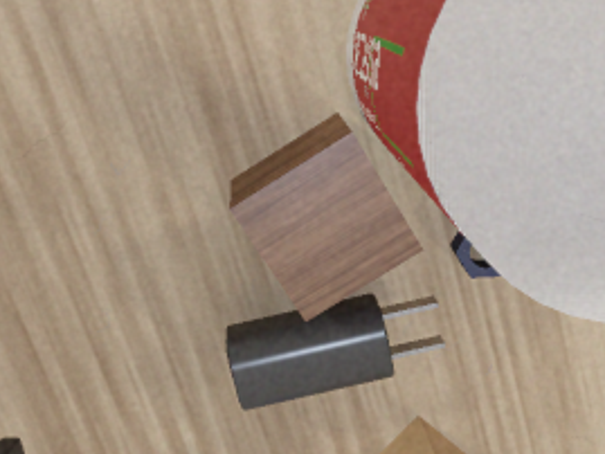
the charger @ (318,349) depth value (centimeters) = 25
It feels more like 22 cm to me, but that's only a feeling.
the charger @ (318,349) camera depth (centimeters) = 25
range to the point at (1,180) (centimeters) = 26
